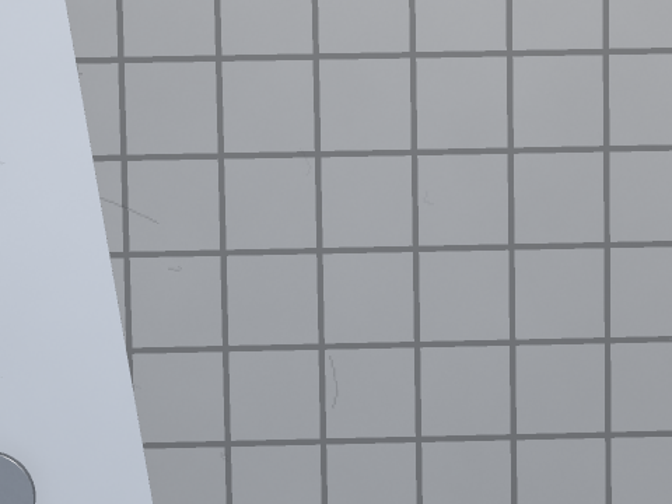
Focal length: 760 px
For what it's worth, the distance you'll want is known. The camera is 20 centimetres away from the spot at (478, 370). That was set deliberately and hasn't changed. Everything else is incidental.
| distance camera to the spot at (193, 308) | 20 centimetres |
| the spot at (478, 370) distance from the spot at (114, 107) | 12 centimetres |
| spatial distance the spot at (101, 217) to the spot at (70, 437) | 6 centimetres |
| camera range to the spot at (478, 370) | 20 centimetres |
